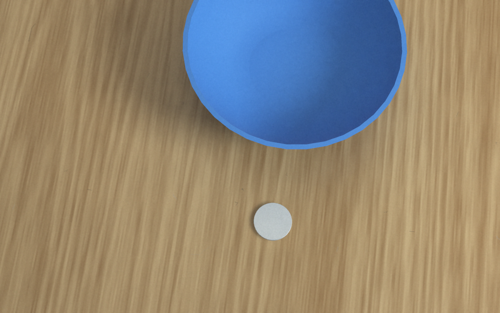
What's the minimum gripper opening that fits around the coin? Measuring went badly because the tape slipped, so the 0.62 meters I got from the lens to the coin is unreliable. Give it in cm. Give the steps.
Depth ~ 53.6 cm
Edges: (253, 221), (291, 221)
Size in the image = 291 - 253 = 38 px
Focal length ~ 860 px
Physical size = depth * size in the image / focal length = 53.6 * 38 / 860 = 2.4 cm
